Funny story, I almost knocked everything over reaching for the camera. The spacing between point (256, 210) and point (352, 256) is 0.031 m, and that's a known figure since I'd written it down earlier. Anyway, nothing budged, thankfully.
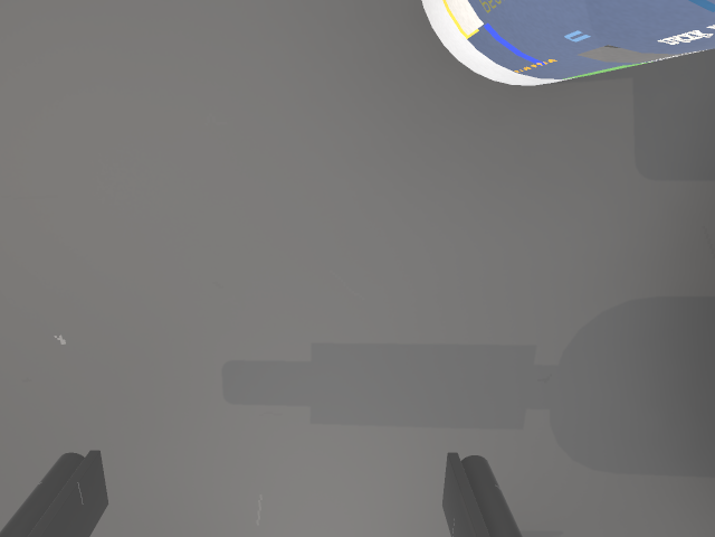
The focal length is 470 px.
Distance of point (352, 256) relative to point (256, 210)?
0.031 m
